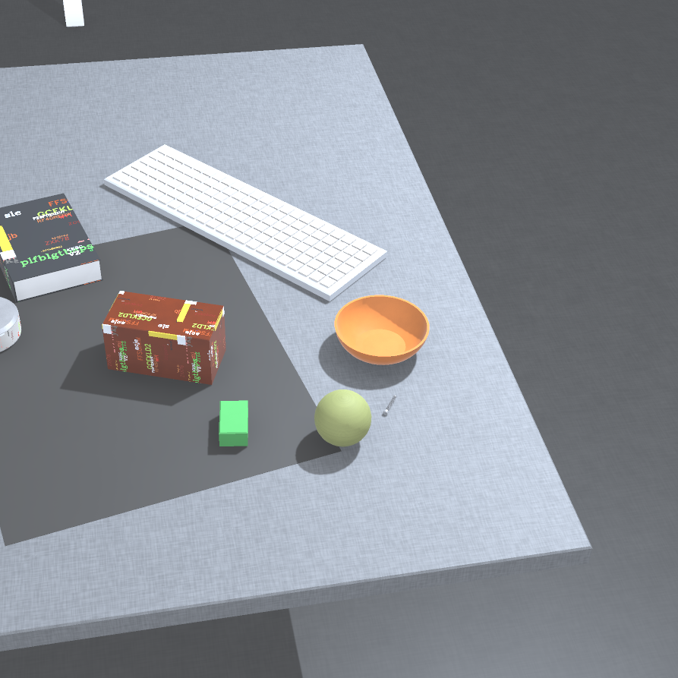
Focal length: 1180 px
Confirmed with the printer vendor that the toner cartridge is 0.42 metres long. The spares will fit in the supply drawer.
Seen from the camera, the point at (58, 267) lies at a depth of 1.57 metres.
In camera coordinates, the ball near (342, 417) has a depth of 1.34 metres.
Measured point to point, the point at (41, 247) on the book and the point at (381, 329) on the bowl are 0.48 metres apart.
